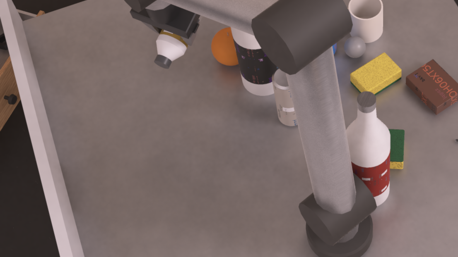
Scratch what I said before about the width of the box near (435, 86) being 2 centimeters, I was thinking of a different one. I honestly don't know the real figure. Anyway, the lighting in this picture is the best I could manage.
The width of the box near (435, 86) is 10 centimeters.
